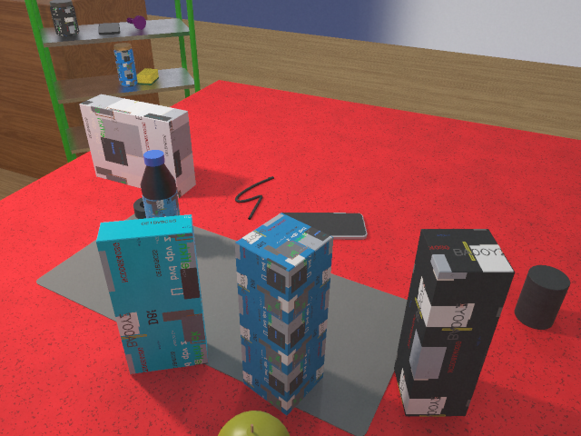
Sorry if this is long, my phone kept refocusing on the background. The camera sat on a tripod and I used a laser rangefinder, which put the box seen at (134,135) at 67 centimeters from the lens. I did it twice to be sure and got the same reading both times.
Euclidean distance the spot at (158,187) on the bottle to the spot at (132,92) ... 93.5 centimeters
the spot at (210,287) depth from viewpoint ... 54.1 centimeters
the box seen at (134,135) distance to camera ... 67 centimeters
